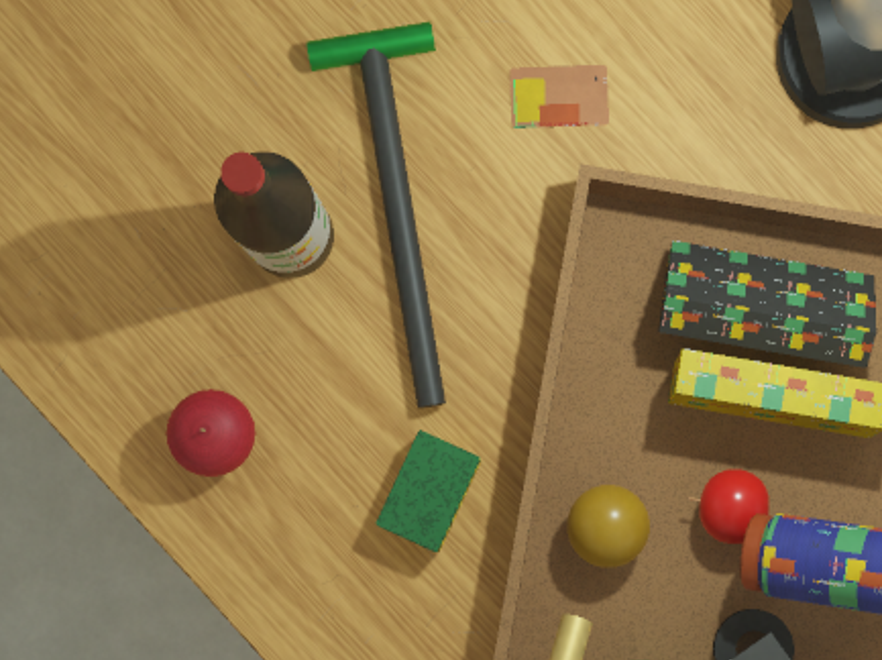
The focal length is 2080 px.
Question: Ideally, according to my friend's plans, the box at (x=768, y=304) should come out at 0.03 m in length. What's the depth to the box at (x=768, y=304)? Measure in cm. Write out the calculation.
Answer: Actual span ≈ 17.8 cm
Endpoints: (665, 286), (874, 322)
Apparent span = √((874 − 665)² + (322 − 286)²) = 212 px
Depth = focal length × actual span / apparent span = 2080 × 17.8 / 212 = 174.6 cm
